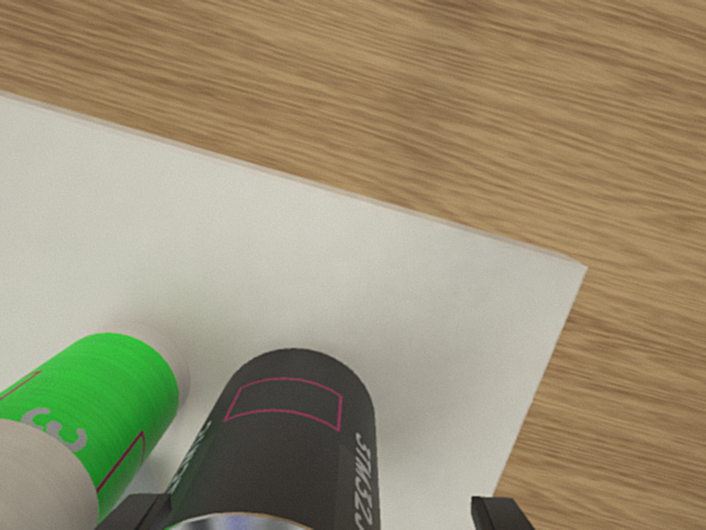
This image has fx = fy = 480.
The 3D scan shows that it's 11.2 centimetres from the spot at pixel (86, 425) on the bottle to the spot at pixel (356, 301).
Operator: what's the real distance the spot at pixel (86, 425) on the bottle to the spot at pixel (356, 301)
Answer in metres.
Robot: 0.112 meters
